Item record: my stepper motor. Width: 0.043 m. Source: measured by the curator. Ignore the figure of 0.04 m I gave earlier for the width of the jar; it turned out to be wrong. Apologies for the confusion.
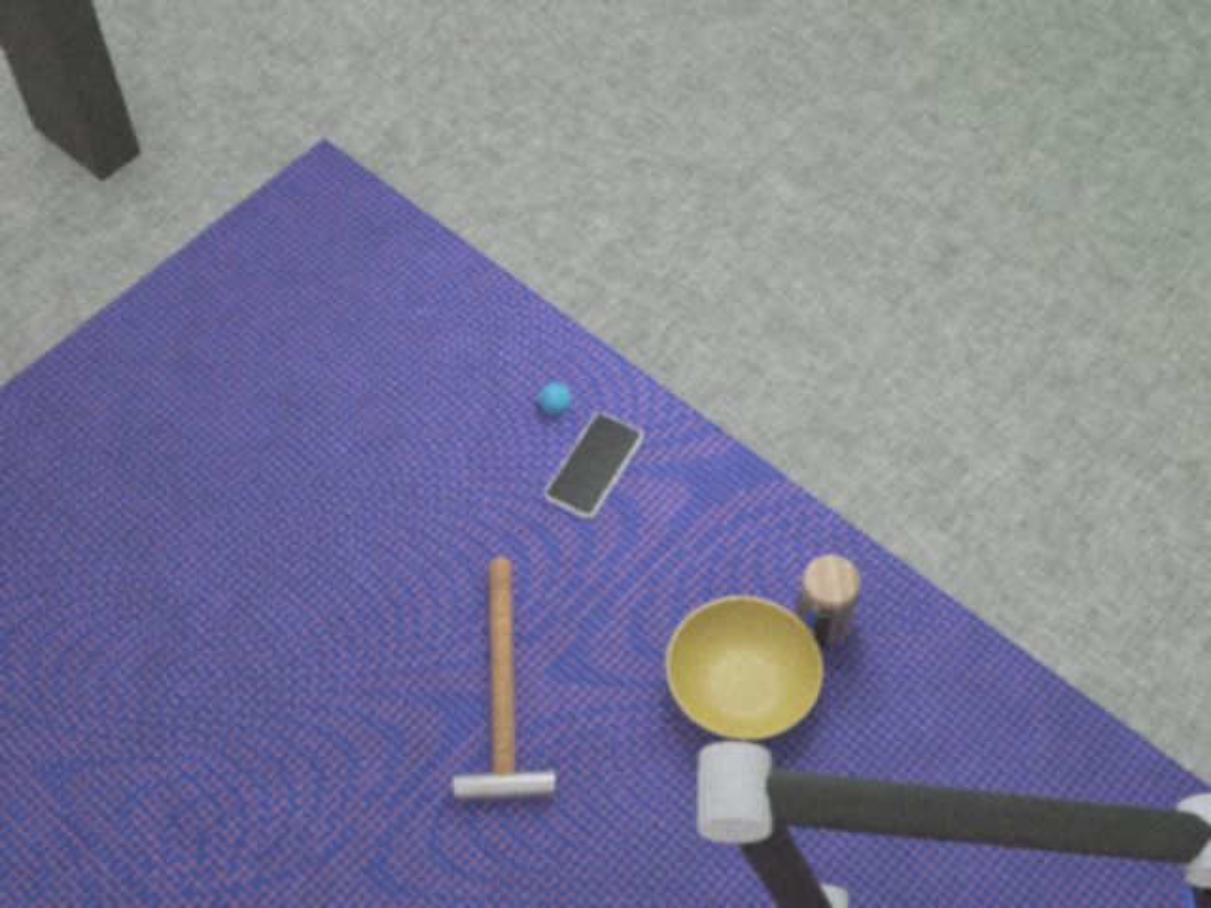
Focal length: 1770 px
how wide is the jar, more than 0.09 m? no
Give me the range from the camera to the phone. 2.17 m
